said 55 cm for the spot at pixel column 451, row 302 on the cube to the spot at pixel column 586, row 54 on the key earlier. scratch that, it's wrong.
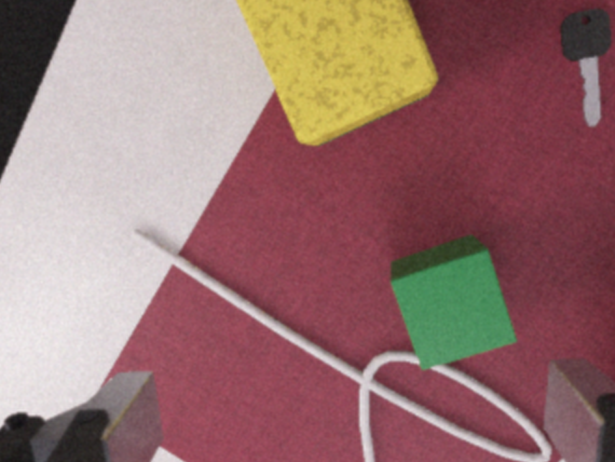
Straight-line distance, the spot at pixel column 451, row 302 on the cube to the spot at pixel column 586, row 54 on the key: 12 cm.
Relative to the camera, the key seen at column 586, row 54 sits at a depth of 21 cm.
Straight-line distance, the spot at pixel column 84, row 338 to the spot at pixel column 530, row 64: 25 cm.
